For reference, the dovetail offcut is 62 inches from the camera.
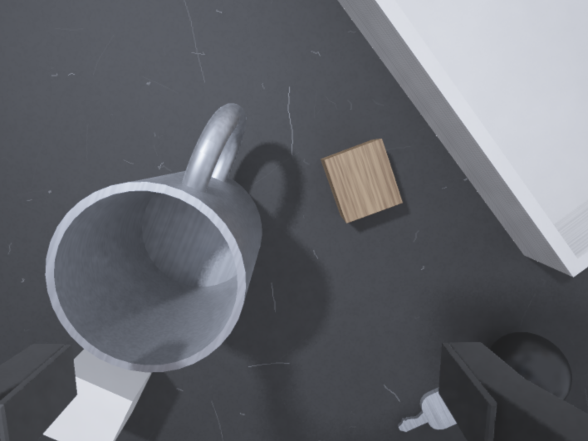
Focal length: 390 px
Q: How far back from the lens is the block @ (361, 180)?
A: 8 inches
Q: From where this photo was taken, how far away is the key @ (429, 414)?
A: 10 inches
